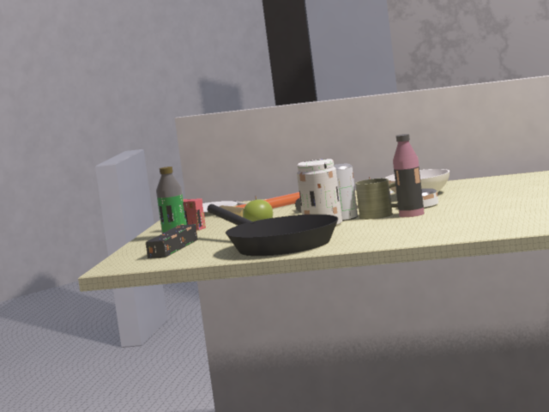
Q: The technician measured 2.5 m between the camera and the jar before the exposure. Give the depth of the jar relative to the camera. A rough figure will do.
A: 2.5 m
